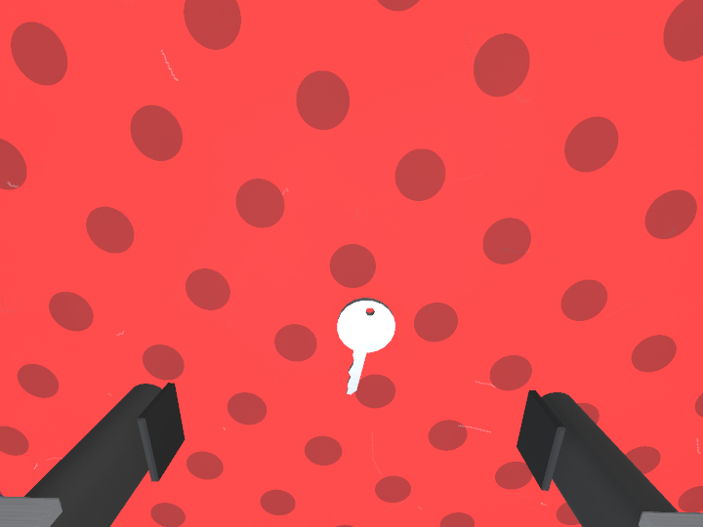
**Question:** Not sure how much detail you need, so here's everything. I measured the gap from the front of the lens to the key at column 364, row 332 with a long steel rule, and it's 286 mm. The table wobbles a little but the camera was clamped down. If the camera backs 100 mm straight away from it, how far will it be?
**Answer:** 386 mm

